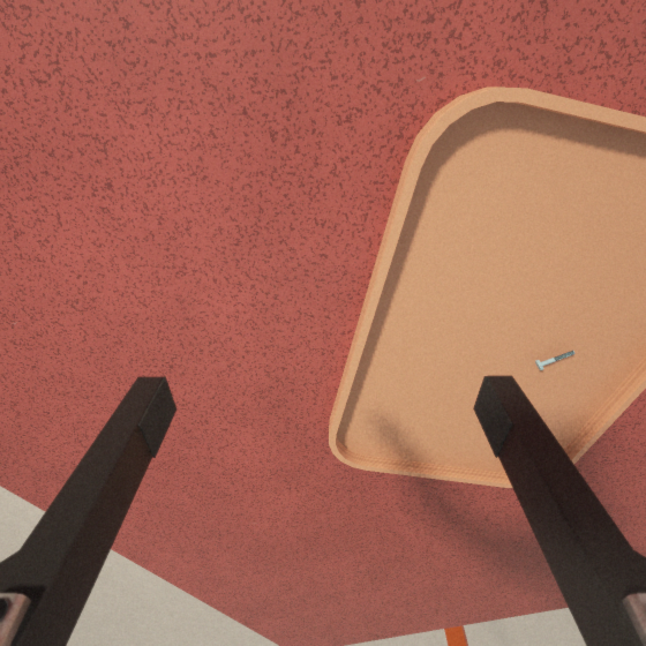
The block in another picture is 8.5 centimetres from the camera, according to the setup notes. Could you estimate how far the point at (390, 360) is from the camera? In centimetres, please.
24.8 cm
